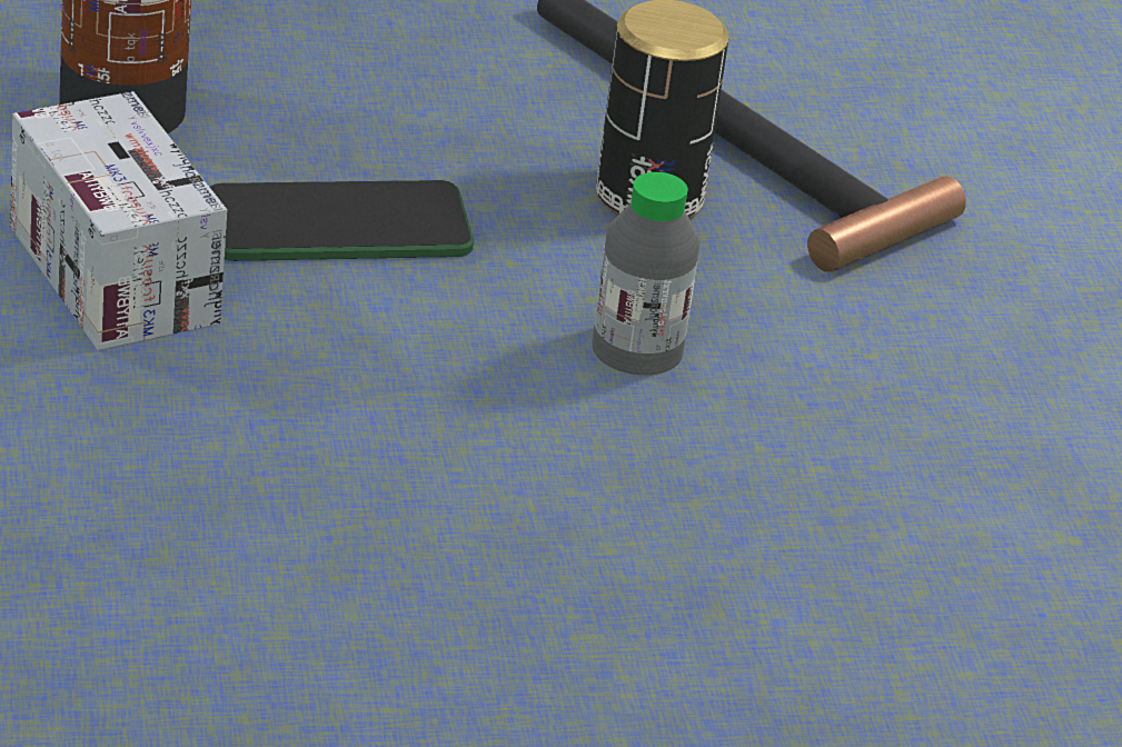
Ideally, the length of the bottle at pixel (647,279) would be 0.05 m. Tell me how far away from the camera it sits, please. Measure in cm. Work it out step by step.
Physical size: about 11.7 cm
Endpoints: (633, 374), (662, 172)
Apparent size = sqrt((662 - 633)^2 + (374 - 172)^2) = 204 px
Focal length: about 3480 px
Depth = focal length * physical size / apparent size = 3480 * 11.7 / 204 = 199.6 cm
